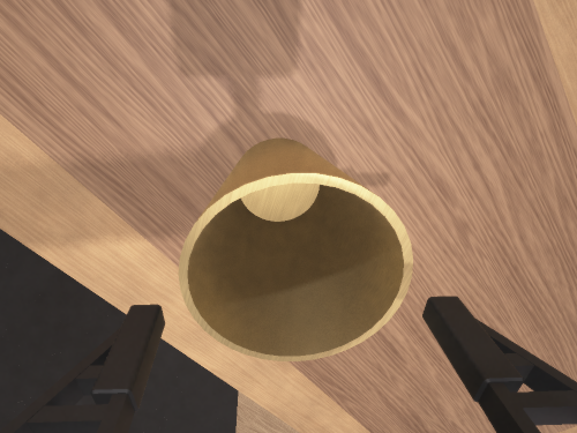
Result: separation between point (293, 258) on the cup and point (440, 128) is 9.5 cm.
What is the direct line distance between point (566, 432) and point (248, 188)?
~38.9 cm
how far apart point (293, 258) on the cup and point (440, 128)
9.5 cm
